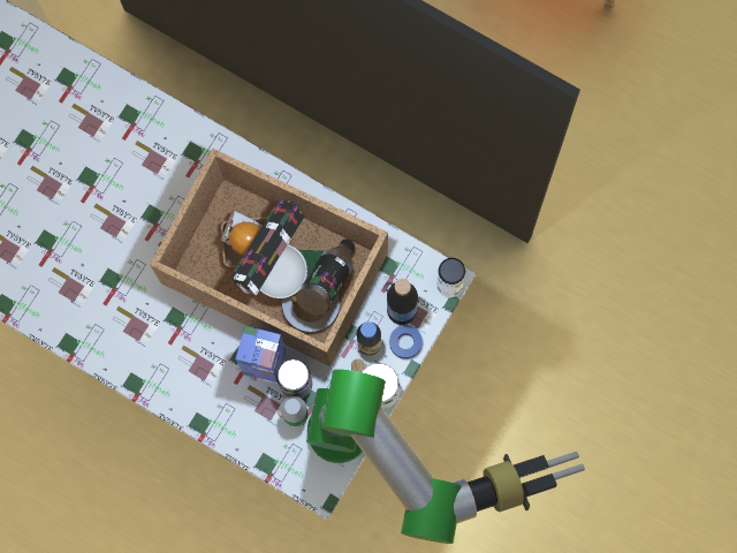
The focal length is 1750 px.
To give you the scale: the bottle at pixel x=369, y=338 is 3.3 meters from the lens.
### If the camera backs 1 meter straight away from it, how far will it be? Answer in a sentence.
That would be 4.3 meters.

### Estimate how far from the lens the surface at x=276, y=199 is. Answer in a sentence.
The surface at x=276, y=199 sits 3.5 meters from the camera.

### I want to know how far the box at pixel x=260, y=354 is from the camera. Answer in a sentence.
The box at pixel x=260, y=354 has a depth from the camera of 3.3 meters.

